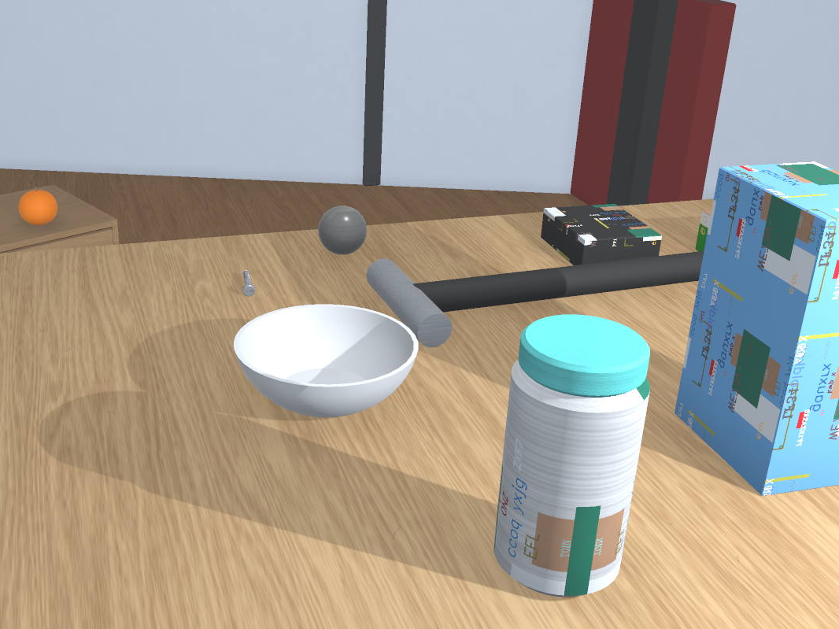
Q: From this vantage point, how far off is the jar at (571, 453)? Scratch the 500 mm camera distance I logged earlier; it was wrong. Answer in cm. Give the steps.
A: Real size ≈ 13.4 cm
Opposite edges: (545, 593), (591, 315)
Size in the image = sqrt((591 - 545)^2 + (593 - 315)^2) = 282 px
Focal length ≈ 1010 px
Distance from the camera = focal length * real size / size in the image = 1010 * 13.4 / 282 = 48.0 cm
